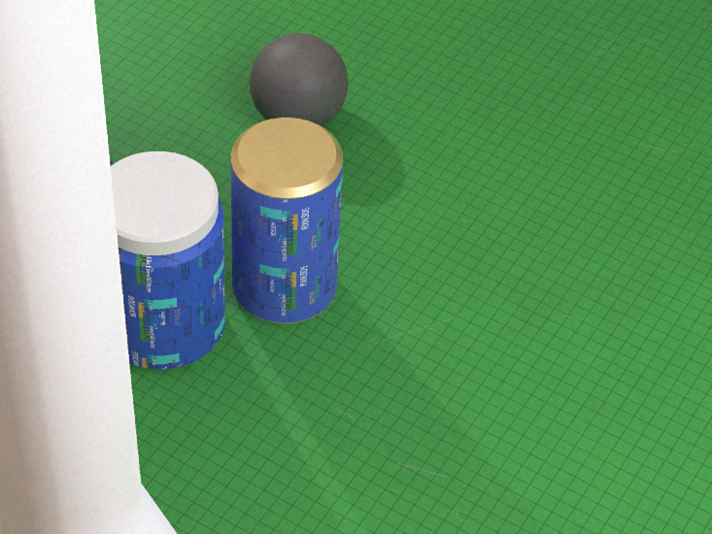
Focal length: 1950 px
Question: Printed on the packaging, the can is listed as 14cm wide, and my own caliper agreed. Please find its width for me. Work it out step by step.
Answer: True size ~ 14.0 cm (from the question)
So the width is 14.0 cm.
